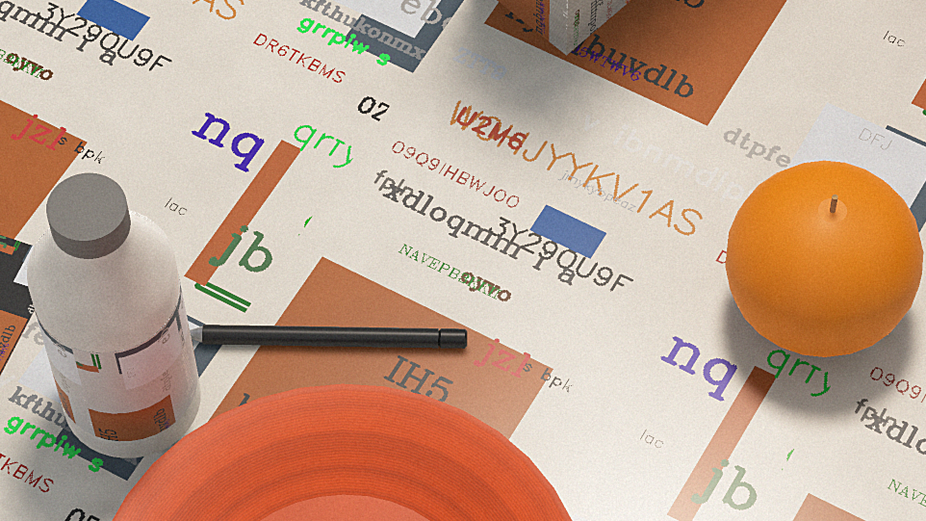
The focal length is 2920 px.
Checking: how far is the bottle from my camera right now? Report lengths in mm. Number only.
1115

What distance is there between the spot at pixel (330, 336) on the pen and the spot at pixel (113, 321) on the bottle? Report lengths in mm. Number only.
135

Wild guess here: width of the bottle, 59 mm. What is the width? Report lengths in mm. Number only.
56

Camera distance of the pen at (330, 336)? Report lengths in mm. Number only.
1227

